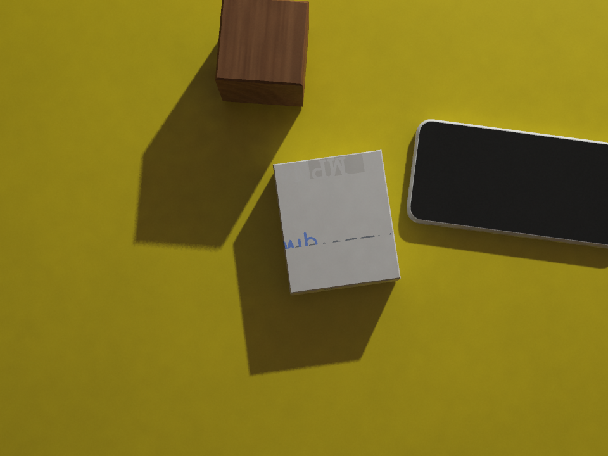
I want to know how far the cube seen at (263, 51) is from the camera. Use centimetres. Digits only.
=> 57.1
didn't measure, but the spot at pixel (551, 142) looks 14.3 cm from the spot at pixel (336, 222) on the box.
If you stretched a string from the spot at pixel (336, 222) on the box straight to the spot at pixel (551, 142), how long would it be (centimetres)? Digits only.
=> 15.6
